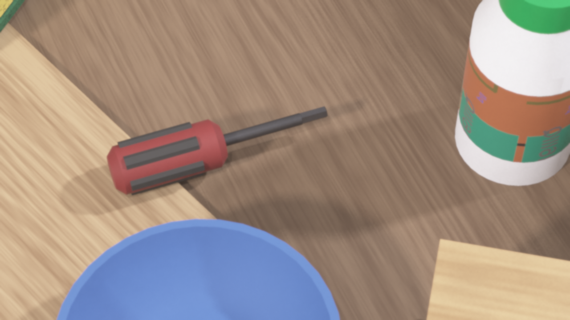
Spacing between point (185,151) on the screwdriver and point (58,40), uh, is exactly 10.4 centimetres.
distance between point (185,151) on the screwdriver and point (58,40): 10.4 centimetres
